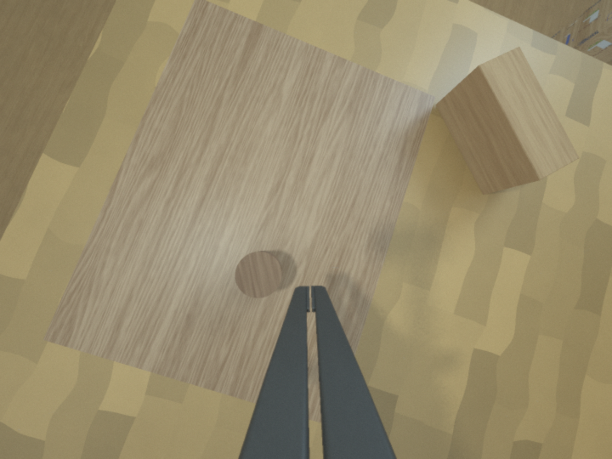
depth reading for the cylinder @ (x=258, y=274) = 8.2 inches.
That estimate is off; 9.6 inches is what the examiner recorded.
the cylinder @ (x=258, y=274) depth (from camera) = 9.6 inches.
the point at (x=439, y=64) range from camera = 13.5 inches.
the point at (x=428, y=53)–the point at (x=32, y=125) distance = 67.3 inches.
